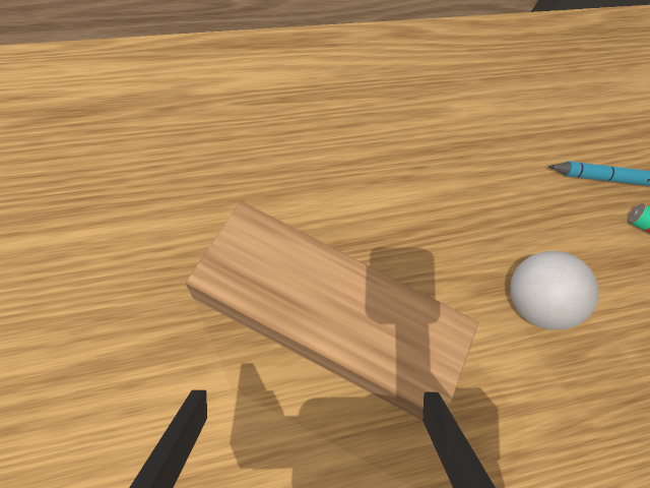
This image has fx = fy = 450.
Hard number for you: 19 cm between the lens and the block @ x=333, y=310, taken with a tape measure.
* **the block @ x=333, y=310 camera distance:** 19 cm
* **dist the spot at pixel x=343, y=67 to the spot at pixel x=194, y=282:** 17 cm
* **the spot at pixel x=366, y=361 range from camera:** 18 cm
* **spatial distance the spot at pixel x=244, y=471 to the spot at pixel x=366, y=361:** 7 cm
